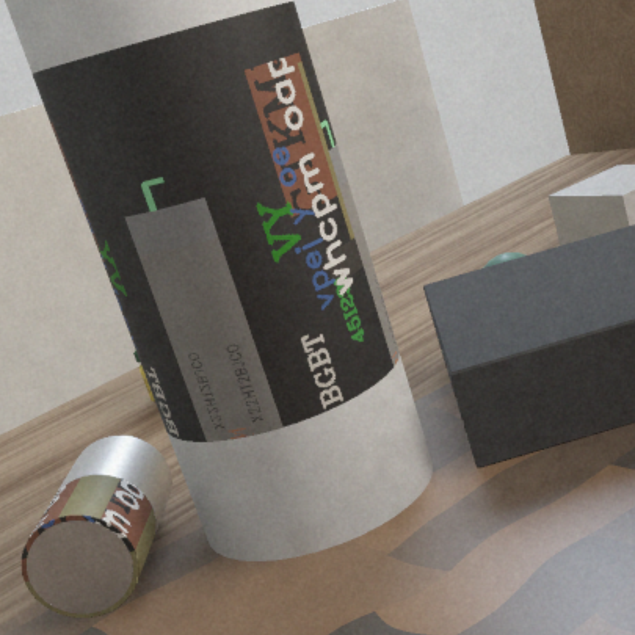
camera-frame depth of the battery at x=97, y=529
approx. 318 millimeters
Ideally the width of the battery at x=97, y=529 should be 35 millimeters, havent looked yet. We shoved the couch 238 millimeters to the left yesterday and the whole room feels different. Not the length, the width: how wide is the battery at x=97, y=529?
approx. 32 millimeters
